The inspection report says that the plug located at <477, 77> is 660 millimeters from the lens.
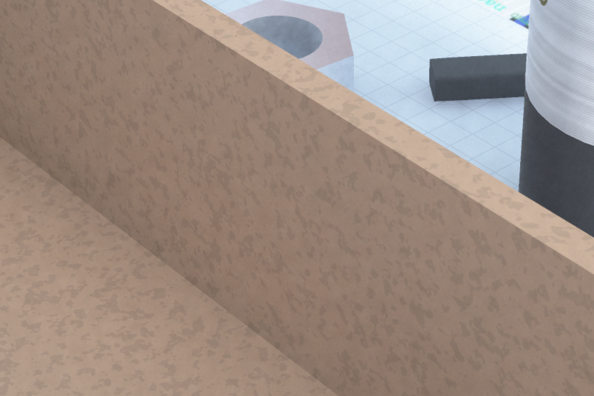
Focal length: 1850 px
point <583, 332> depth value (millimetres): 429
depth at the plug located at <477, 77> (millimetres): 660
